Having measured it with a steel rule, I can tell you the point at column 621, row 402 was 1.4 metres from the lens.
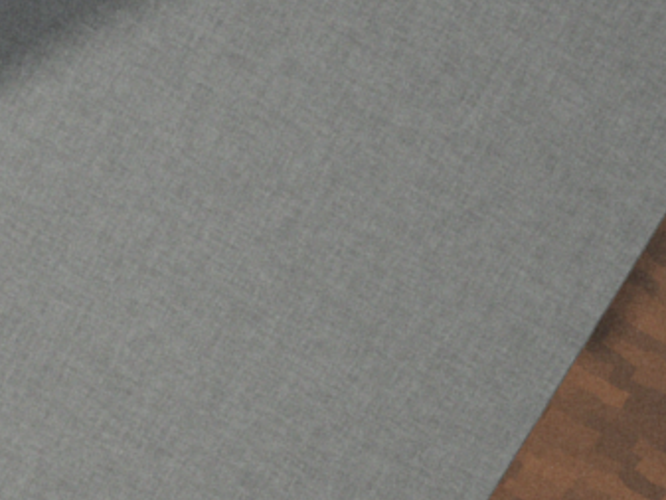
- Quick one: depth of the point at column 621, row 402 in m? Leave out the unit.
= 1.4
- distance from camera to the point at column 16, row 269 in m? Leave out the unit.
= 0.485
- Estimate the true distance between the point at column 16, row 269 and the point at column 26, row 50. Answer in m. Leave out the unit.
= 0.122
